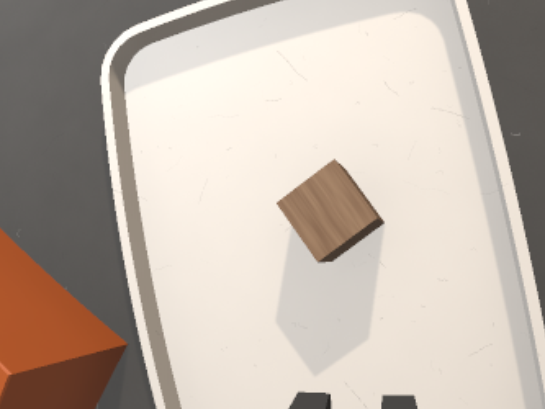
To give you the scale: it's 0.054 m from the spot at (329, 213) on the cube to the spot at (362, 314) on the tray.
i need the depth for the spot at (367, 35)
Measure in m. 0.266 m
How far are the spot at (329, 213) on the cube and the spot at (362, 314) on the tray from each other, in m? 0.054 m
